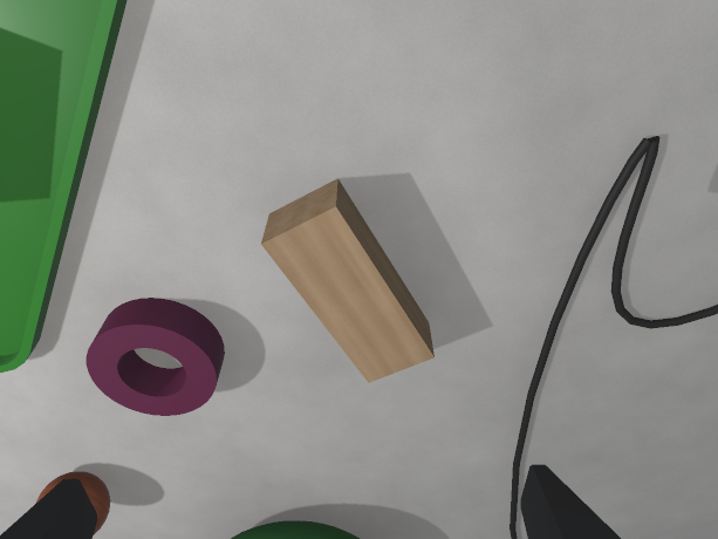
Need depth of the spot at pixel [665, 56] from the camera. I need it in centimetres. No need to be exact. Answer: 19 cm
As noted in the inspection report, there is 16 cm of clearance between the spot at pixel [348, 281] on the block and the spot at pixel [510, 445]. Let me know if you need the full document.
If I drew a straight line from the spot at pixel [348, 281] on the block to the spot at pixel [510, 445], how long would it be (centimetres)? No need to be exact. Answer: 16 cm
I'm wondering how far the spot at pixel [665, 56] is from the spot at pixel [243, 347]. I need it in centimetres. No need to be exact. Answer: 21 cm
